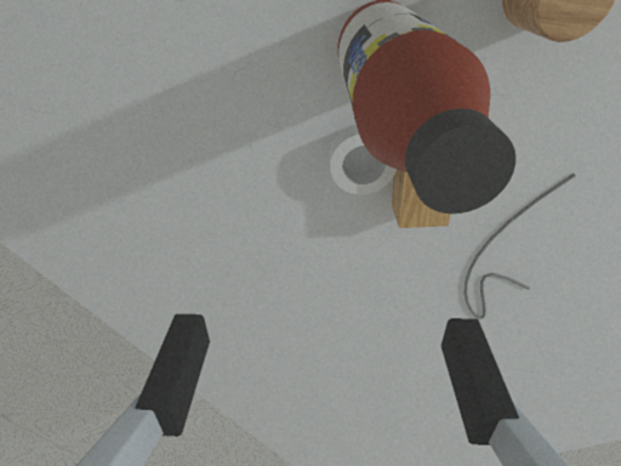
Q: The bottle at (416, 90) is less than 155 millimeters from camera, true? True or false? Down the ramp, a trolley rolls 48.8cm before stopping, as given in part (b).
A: True.
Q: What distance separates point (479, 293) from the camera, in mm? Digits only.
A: 393
